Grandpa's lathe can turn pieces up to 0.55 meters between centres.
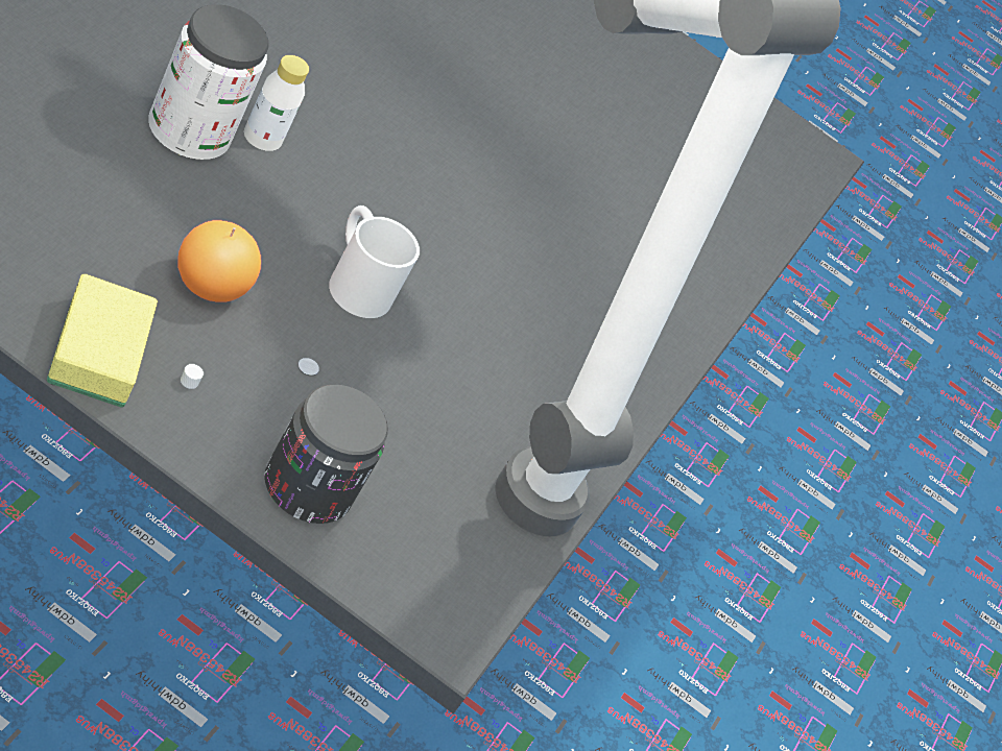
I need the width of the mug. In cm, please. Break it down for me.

Distance: about 209.0 cm
Edge pixels: (343, 252), (403, 282)
Apparent size = sqrt((403 - 343)^2 + (282 - 252)^2) = 67 px
Focal length: about 2120 px
Real size = distance * apparent size / focal length = 209.0 * 67 / 2120 = 6.6 cm
